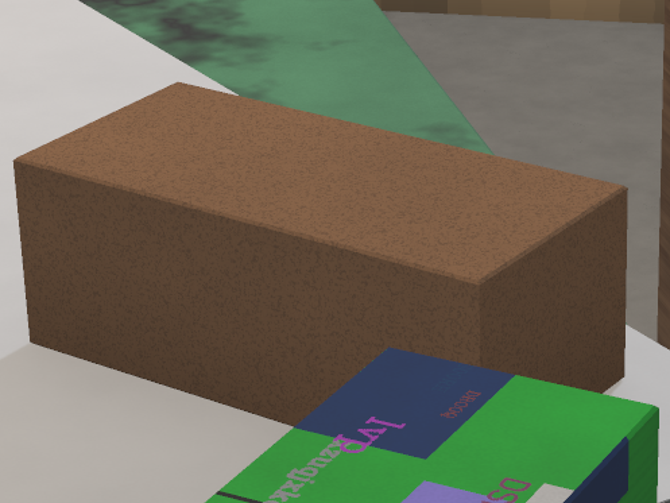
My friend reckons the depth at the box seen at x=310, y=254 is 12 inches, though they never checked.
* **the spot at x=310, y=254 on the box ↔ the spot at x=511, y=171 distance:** 3 inches.
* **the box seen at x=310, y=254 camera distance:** 25 inches.
